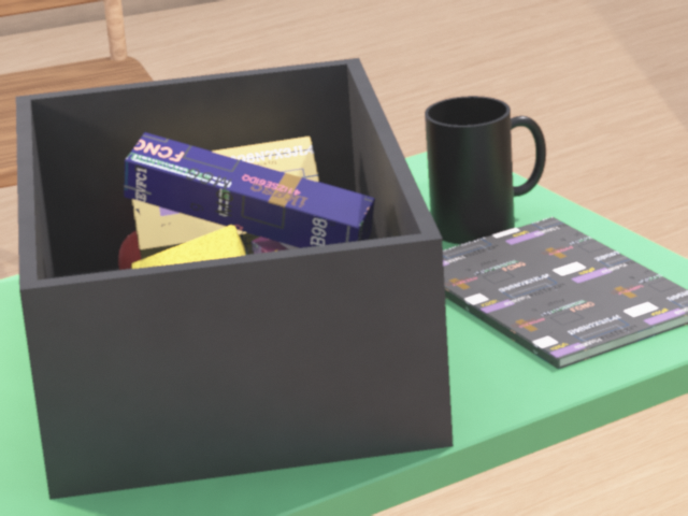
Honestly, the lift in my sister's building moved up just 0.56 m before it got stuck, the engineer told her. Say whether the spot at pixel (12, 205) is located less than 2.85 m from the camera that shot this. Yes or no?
no

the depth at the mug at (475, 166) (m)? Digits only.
1.92

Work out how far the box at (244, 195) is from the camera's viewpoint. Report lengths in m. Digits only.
1.69

